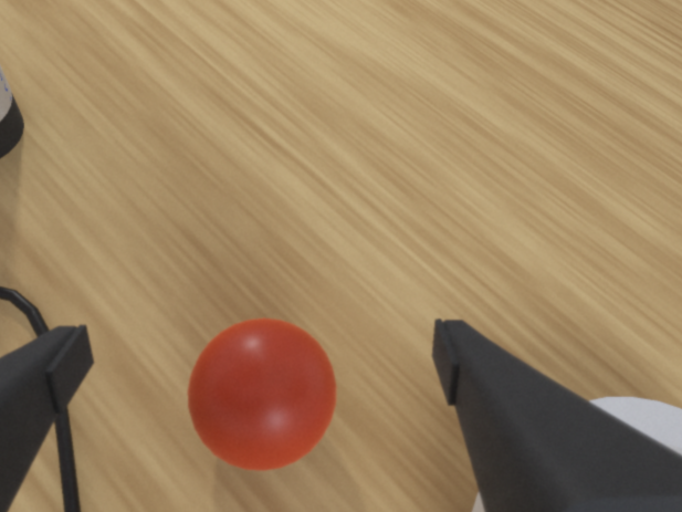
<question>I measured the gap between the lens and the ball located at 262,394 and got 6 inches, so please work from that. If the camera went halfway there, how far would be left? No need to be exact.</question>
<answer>3 inches</answer>
